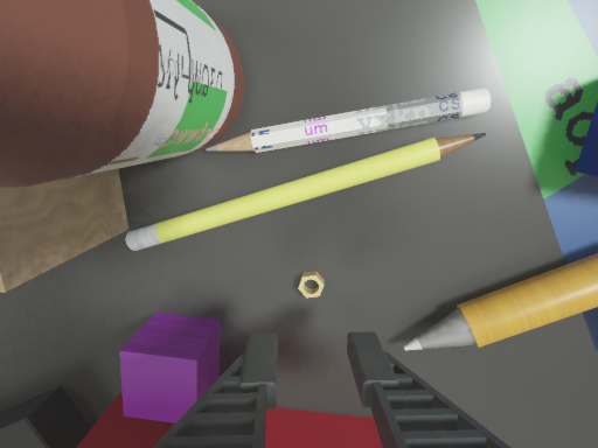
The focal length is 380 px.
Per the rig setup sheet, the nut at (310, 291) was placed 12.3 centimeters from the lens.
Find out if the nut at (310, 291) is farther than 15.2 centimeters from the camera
No

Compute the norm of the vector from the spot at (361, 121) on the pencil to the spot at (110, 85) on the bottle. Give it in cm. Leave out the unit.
7

